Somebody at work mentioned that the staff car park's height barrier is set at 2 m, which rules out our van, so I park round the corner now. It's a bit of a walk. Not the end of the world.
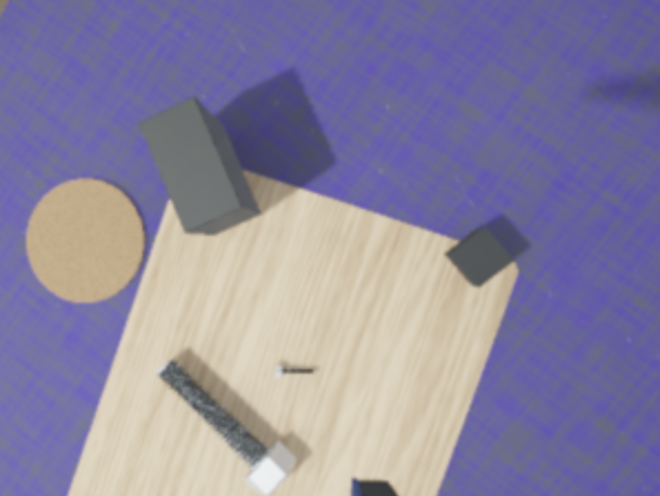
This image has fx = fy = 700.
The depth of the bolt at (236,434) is 0.469 m.
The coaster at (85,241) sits 0.488 m from the camera.
